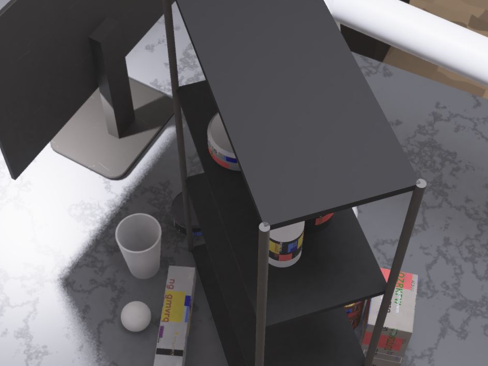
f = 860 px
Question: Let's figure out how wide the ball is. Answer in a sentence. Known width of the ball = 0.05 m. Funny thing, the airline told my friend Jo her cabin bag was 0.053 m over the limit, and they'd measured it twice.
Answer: The width of the ball is 0.05 m.

